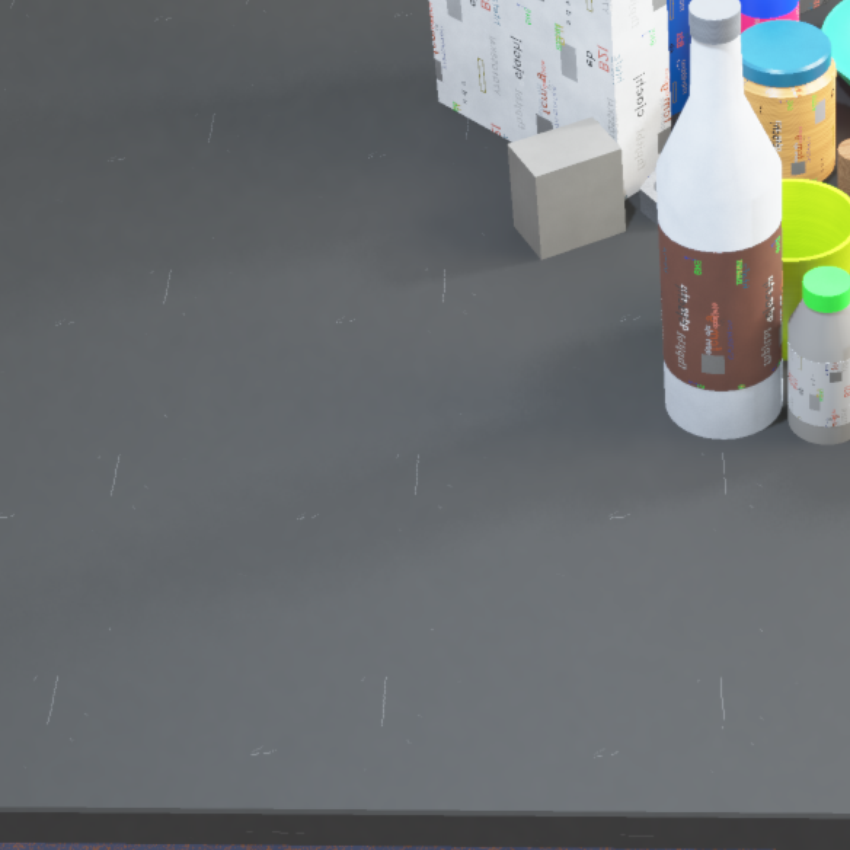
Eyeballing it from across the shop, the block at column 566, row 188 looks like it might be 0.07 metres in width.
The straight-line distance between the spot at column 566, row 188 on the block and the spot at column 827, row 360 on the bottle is 0.27 metres.
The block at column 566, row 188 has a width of 0.08 metres.
